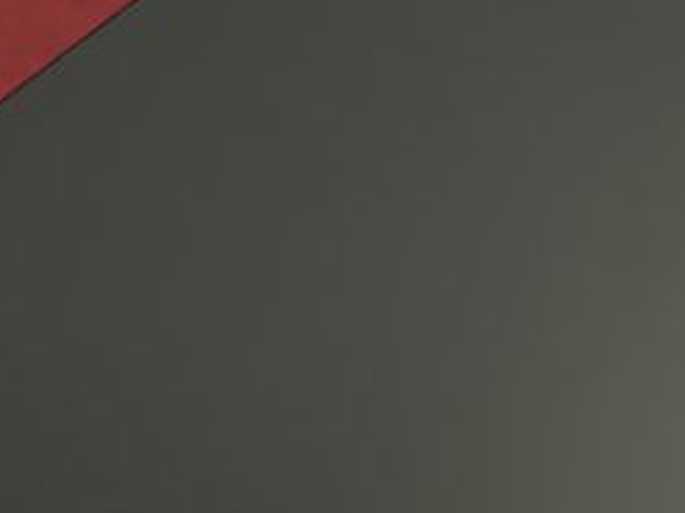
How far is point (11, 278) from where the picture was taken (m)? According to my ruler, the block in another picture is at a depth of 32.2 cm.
0.212 m
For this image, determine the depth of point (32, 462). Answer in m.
0.202 m
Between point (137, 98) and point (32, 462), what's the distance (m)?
0.082 m
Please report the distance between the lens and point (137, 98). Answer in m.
0.223 m
